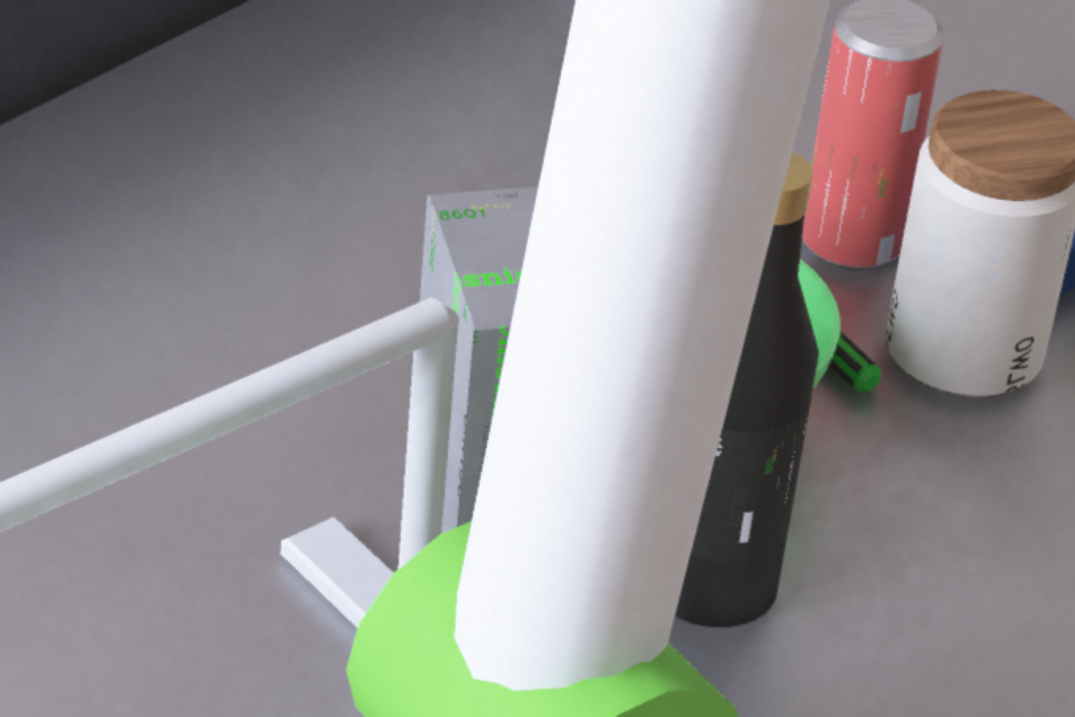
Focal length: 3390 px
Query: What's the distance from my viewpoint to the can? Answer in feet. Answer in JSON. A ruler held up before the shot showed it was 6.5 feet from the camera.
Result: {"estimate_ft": 6.5}
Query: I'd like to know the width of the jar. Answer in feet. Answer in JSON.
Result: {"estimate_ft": 0.3}
